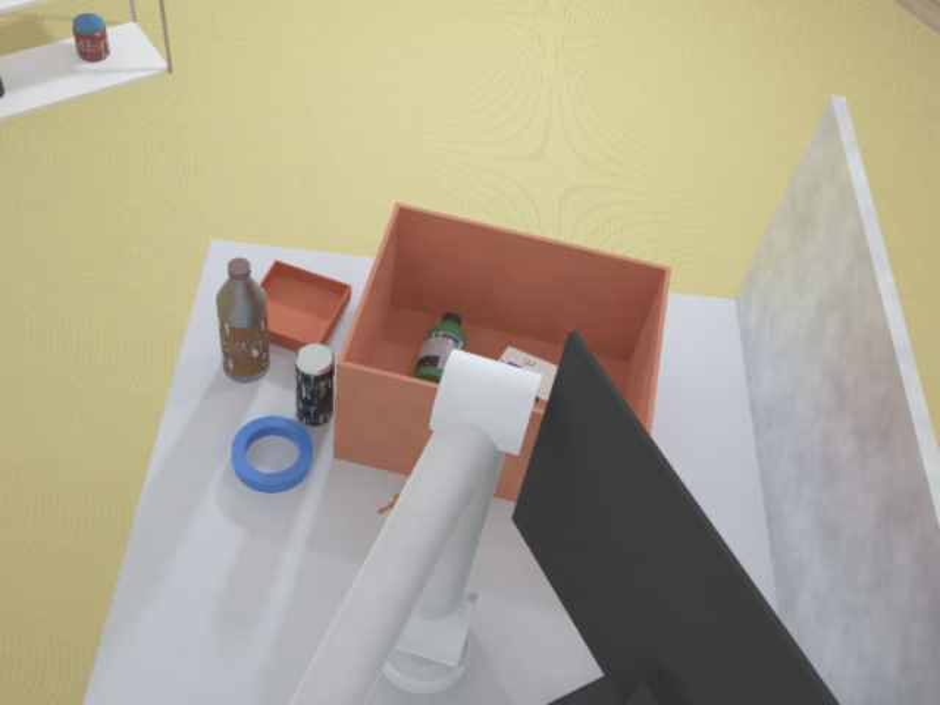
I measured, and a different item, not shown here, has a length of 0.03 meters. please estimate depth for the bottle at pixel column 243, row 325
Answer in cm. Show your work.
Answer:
Physical size ≈ 6.5 cm
Edges: (217, 321), (265, 319)
Apparent size = √((265 - 217)² + (321 - 319)²) = 48 px
Focal length ≈ 1070 px
Depth = focal length × physical size / apparent size = 1070 × 6.5 / 48 = 144.9 cm
